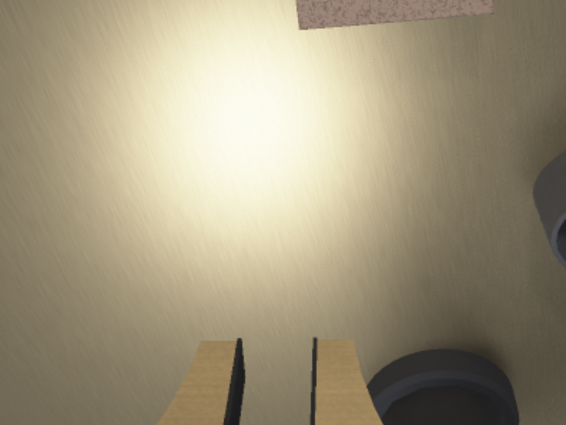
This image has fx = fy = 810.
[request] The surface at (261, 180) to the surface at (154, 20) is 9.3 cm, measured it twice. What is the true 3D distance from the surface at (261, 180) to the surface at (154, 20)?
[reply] It's 9.3 cm.
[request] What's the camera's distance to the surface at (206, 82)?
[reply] Depth: 38.4 cm.
